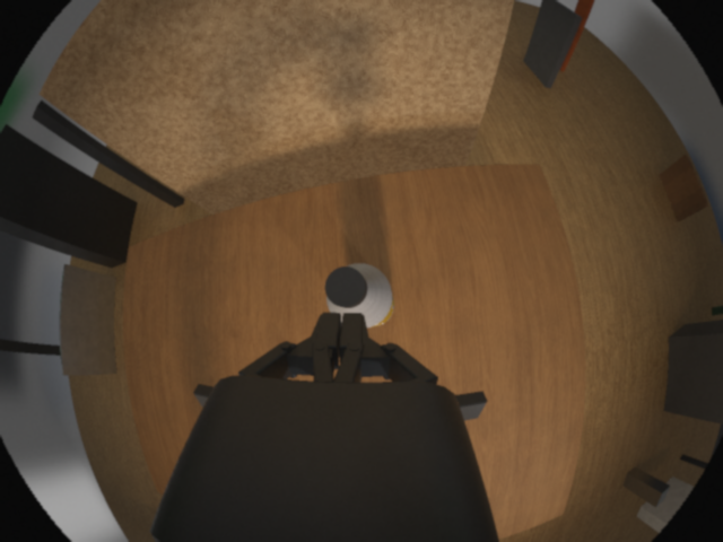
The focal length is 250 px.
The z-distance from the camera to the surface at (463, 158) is 79.5 cm.
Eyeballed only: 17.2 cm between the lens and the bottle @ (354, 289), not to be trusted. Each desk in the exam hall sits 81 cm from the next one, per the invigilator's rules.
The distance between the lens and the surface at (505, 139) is 114.4 cm.
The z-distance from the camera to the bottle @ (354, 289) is 17.6 cm.
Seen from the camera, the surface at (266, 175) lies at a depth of 79 cm.
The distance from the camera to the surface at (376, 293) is 20.9 cm.
